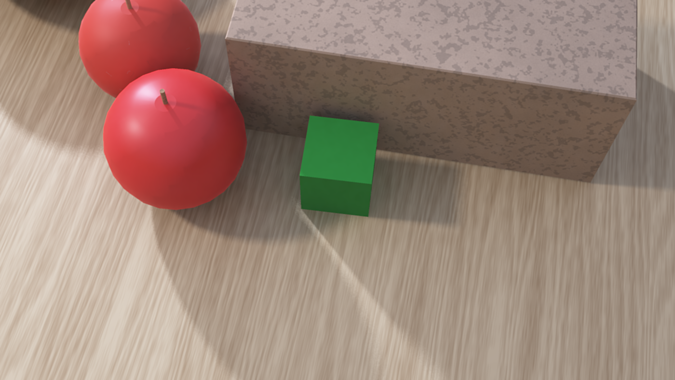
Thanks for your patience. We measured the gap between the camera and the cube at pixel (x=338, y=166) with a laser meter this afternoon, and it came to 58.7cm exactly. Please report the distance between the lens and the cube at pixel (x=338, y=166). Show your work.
Distance from the camera = 58.7 cm (as stated)
Answer: 58.7 cm
